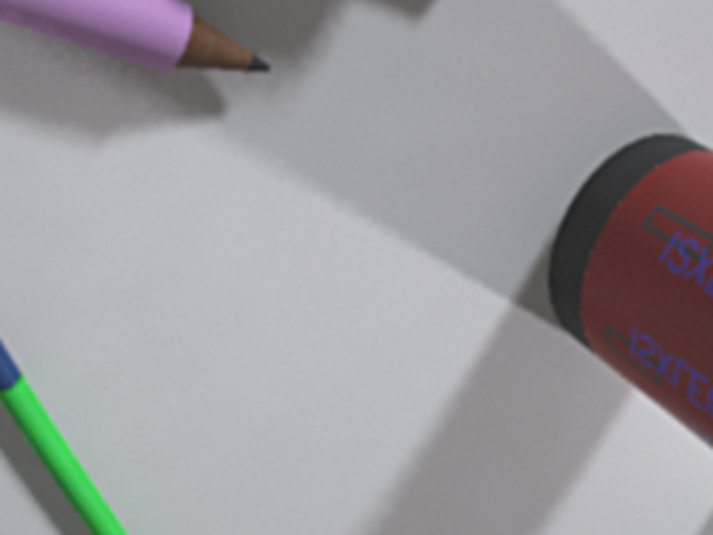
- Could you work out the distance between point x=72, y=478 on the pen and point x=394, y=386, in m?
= 0.086
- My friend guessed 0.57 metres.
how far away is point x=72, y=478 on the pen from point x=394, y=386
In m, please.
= 0.086
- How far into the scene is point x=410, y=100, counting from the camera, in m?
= 0.222
